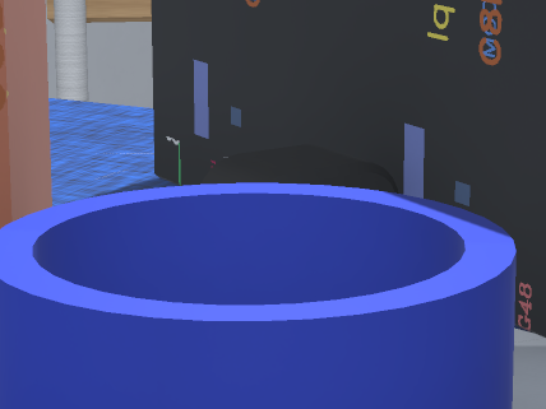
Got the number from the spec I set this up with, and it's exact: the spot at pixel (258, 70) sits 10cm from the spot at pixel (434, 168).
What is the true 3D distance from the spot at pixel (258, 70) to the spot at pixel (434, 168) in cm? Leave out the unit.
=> 10
